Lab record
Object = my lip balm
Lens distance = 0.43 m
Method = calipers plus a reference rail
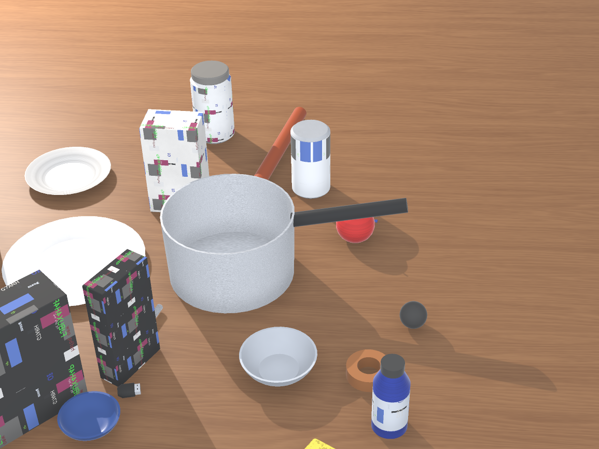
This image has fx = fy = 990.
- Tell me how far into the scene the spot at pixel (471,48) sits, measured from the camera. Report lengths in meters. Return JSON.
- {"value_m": 2.11}
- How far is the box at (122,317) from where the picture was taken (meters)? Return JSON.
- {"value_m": 1.31}
